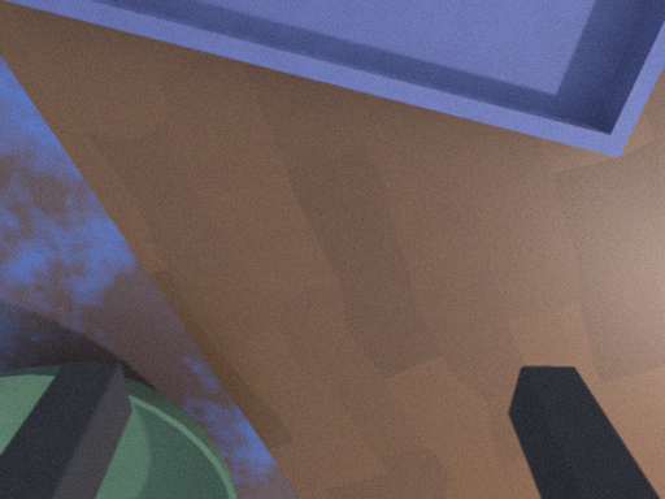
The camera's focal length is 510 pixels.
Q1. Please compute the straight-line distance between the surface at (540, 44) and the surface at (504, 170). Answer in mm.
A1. ~47mm

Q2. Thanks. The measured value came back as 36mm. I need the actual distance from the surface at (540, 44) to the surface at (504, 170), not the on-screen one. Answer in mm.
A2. 36mm

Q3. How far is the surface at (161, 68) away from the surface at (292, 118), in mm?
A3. ~39mm

